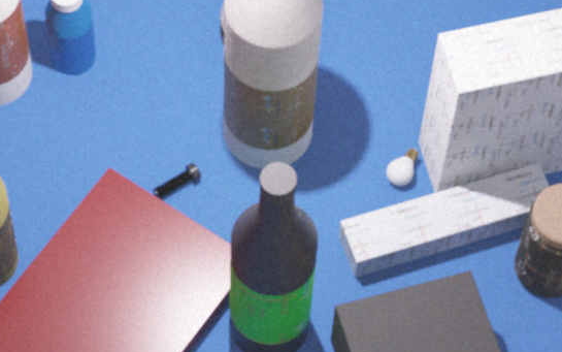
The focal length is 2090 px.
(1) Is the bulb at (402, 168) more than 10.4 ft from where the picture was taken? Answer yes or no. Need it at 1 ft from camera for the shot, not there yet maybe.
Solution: No.
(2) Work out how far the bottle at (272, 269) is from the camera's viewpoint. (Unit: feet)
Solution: About 5.9 ft.
